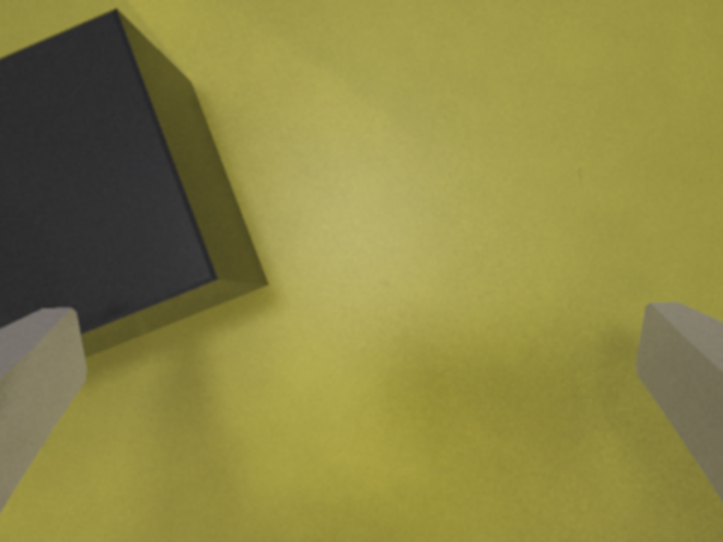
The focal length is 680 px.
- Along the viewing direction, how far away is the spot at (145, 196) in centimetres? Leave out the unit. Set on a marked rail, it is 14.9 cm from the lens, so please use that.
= 14.9
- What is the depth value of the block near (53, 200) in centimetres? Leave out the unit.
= 15.1
